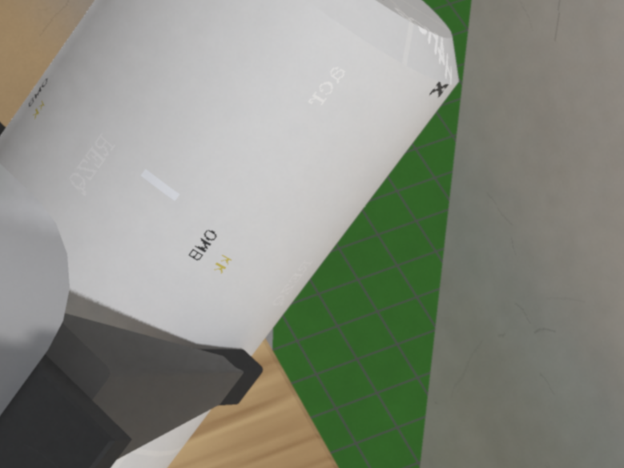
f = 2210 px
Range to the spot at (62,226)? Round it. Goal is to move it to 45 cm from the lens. The distance from the camera to the spot at (62,226) is 39 cm.
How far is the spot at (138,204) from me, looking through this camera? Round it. The spot at (138,204) has a depth from the camera of 39 cm.
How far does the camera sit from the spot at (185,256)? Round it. Seen from the camera, the spot at (185,256) lies at a depth of 39 cm.
